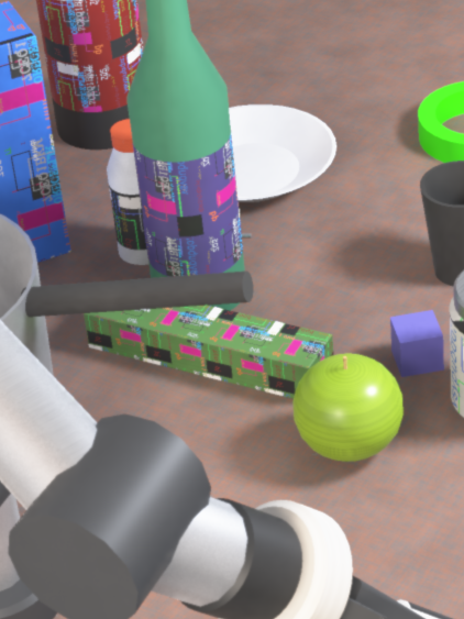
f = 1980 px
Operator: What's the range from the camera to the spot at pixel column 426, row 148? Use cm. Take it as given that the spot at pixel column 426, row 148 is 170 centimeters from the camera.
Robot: 170 centimeters
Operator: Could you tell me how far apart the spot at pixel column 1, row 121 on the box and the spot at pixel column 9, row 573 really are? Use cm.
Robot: 41 centimeters
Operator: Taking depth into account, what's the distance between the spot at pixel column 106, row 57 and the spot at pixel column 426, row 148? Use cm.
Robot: 28 centimeters
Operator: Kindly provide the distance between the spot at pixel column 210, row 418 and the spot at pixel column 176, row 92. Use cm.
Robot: 24 centimeters
